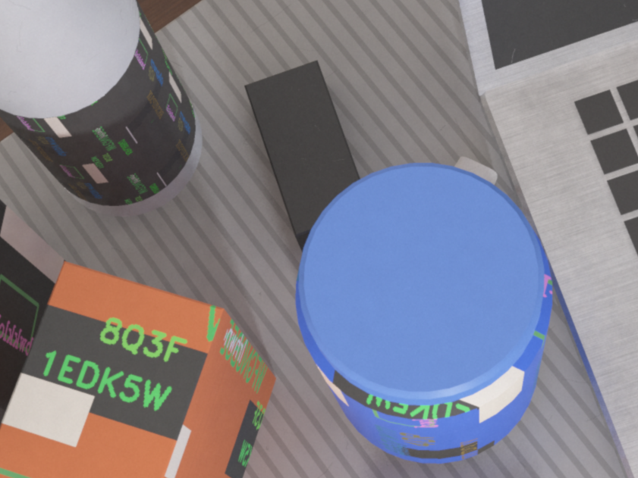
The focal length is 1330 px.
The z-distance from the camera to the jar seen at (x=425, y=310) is 42.4 cm.
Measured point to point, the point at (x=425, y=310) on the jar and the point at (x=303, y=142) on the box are 16 cm apart.
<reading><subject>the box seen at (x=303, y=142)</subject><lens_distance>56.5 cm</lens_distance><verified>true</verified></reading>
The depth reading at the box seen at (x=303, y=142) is 56.5 cm.
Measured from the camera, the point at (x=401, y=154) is 58.4 cm away.
